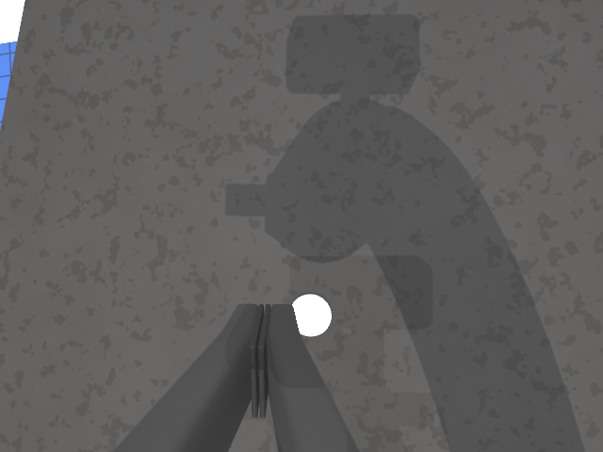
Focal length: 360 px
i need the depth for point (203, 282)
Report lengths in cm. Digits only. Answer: 20.7
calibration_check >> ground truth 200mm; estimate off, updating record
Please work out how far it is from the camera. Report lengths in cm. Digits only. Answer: 20
